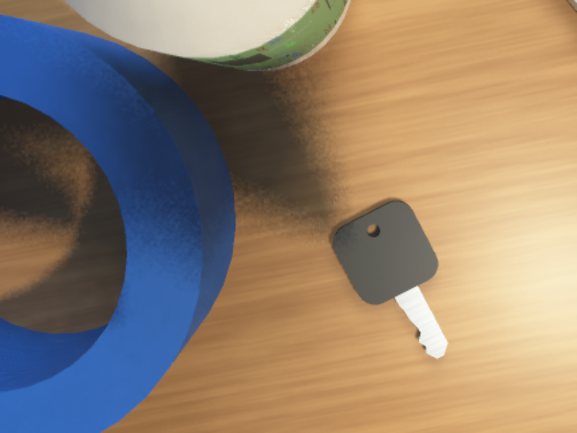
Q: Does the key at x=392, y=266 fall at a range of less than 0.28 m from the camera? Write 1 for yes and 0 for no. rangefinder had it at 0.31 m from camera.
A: 0
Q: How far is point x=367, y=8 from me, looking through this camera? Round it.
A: 0.3 m.
